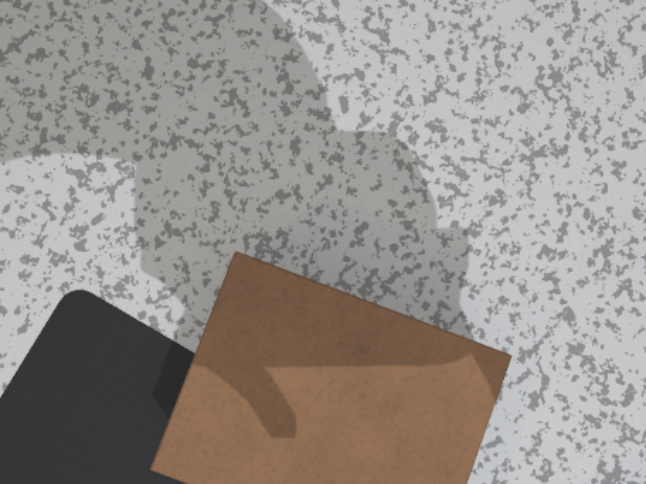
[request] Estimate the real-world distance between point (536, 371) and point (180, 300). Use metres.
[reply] 0.164
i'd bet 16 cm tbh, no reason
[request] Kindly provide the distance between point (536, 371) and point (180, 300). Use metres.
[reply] 0.164
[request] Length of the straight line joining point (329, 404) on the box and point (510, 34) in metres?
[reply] 0.187
